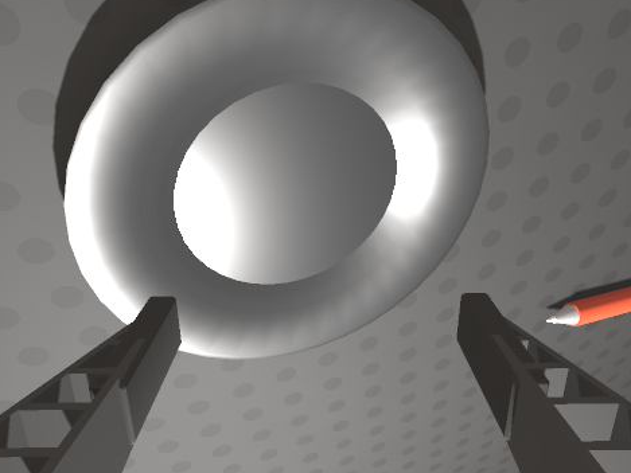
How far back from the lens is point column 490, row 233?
29.2cm.
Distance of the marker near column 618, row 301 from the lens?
36.5cm.
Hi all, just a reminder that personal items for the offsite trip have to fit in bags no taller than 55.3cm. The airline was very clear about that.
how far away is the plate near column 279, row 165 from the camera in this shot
21.3cm.
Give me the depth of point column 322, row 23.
17.4cm.
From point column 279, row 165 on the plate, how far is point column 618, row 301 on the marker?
29.4cm.
